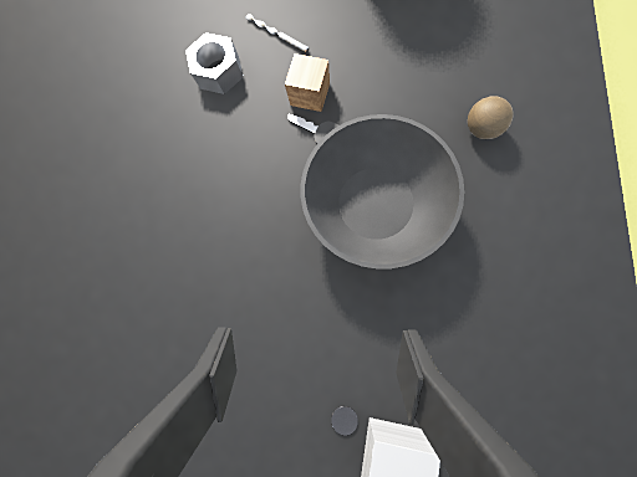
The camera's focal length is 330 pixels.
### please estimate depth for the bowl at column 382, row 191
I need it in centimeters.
25

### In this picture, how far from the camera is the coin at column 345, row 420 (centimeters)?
22

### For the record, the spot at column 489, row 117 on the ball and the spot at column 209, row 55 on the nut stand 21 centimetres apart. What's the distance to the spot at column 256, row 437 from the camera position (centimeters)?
21

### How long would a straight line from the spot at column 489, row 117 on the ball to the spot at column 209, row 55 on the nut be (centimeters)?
21

